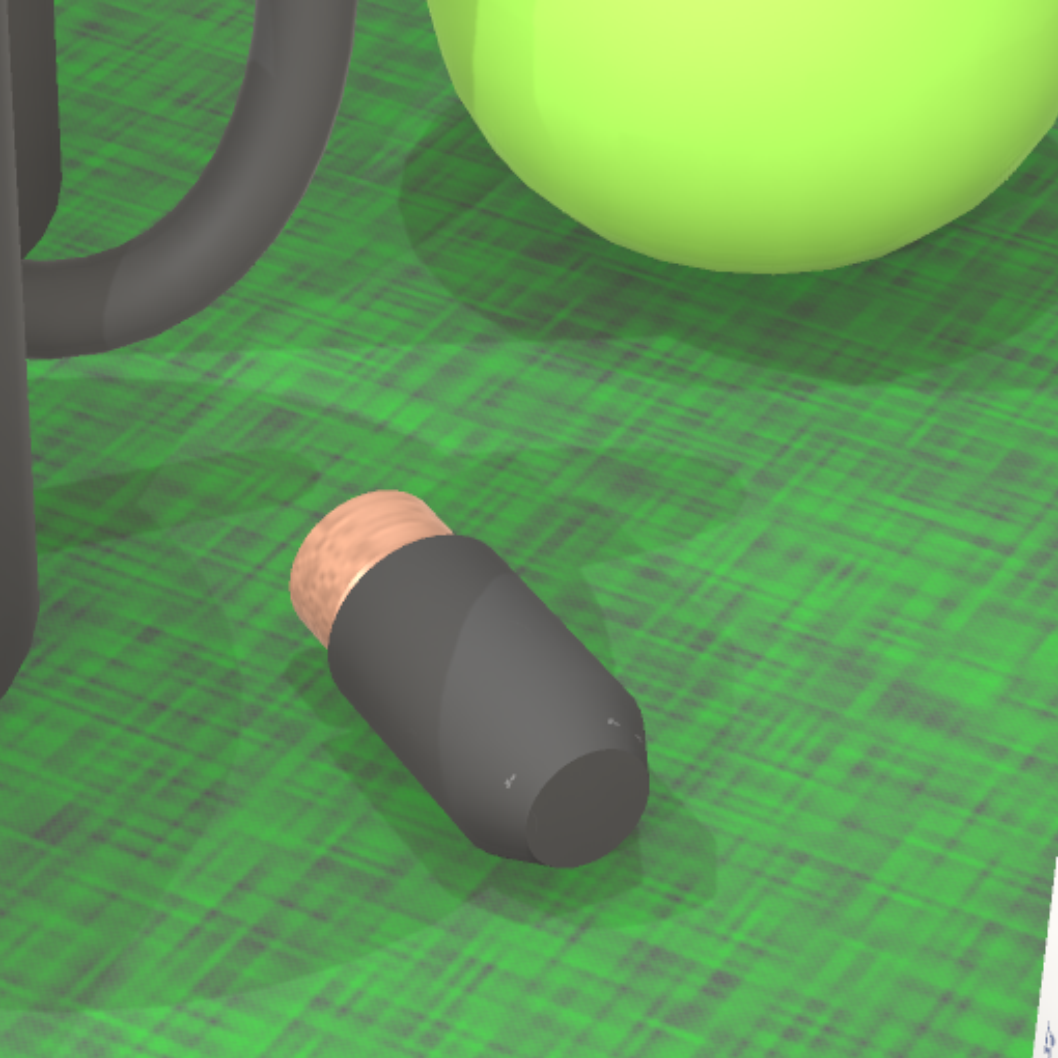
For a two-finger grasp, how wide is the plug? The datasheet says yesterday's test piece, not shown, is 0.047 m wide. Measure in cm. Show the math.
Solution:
Distance ≈ 43.0 cm
Edges: (394, 753), (548, 608)
Apparent span = √((548 − 394)² + (753 − 608)²) = 212 px
Focal length ≈ 4570 px
Actual span = distance × apparent span ÷ focal length = 43.0 × 212 ÷ 4570 = 2.0 cm
